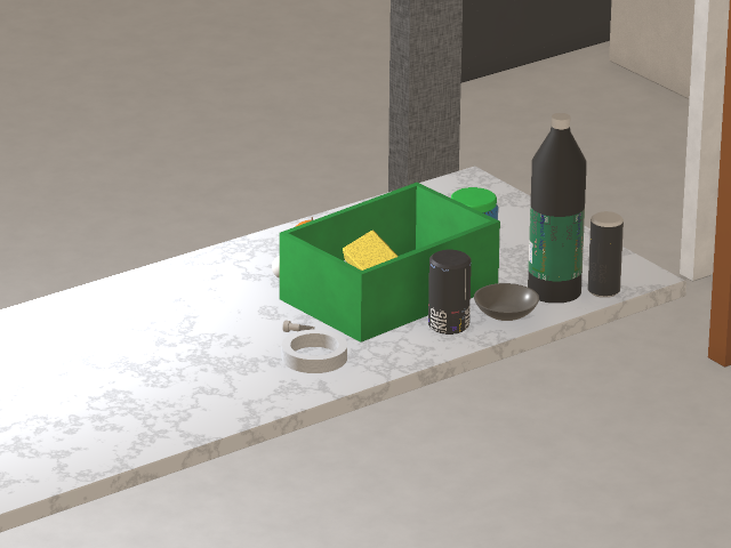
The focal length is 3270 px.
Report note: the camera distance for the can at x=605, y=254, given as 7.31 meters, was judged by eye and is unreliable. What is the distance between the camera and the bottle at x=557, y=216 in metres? 5.24 meters
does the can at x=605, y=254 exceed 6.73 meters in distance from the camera no
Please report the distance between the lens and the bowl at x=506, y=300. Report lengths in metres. 5.3 meters
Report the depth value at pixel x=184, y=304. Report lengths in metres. 5.29 meters
